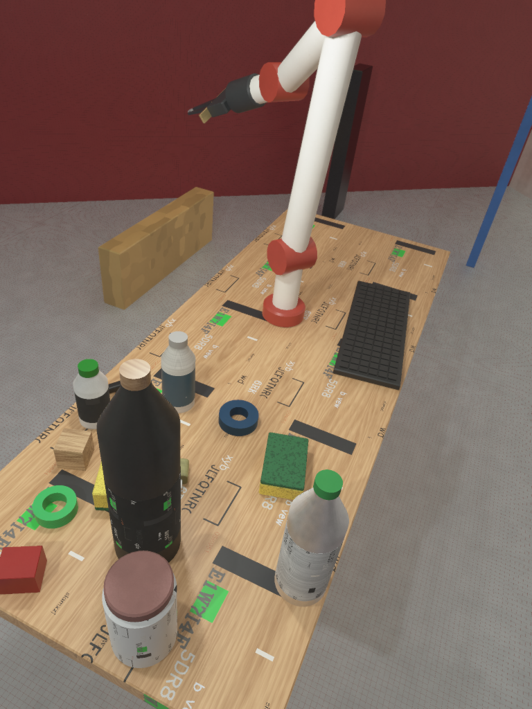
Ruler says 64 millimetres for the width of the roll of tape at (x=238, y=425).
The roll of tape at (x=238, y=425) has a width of 64 millimetres.
